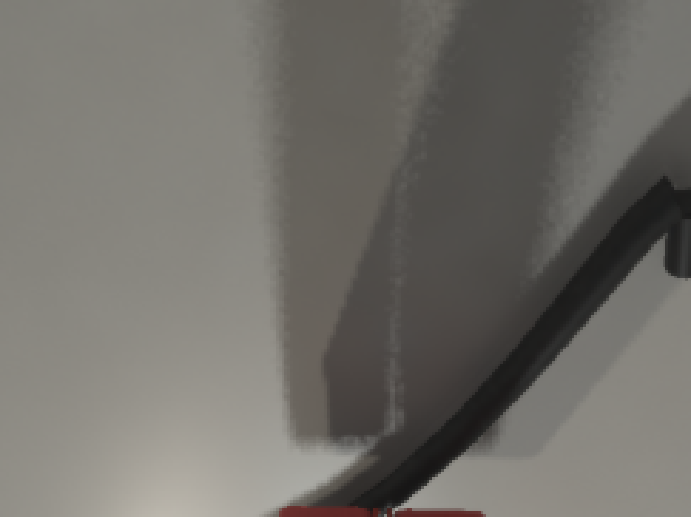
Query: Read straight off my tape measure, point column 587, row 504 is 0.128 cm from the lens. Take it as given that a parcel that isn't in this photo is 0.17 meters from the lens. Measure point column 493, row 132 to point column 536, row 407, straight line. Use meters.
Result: 0.042 meters
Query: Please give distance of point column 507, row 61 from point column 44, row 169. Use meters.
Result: 0.047 meters
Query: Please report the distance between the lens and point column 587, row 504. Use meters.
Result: About 0.128 meters, going by the photo. Is 0.128 cm a typo?
